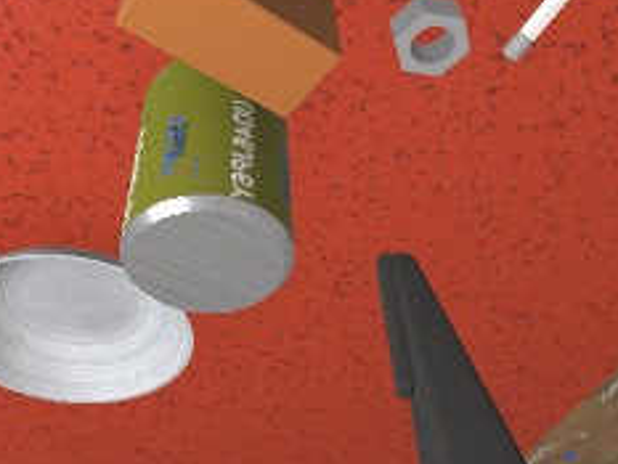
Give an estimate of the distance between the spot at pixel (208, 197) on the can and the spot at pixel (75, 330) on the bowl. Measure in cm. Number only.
27.4
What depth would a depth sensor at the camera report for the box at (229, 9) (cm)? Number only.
28.2
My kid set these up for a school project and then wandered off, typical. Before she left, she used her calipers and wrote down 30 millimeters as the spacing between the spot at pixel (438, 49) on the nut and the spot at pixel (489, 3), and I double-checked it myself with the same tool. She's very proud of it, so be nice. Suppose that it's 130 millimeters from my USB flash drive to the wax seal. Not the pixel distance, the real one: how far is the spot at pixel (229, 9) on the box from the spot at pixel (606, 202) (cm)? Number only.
27.2
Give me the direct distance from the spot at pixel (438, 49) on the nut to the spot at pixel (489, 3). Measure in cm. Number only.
3
